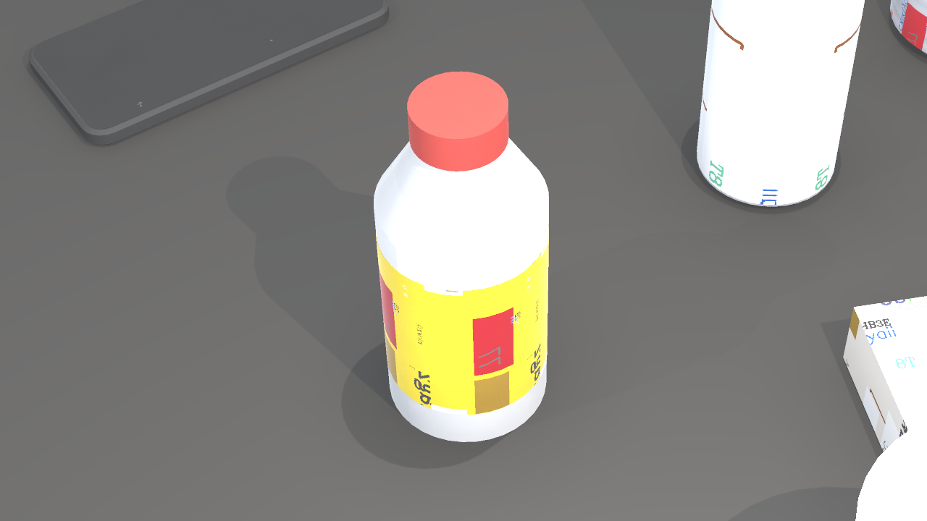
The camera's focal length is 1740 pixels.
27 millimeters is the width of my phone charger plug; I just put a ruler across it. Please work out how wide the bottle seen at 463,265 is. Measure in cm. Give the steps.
Distance from the camera: about 54.4 cm
Opposite edges: (378, 256), (547, 256)
Size in the image = 547 - 378 = 169 px
Real size = distance from the camera * size in the image / focal length = 54.4 * 169 / 1740 = 5.3 cm
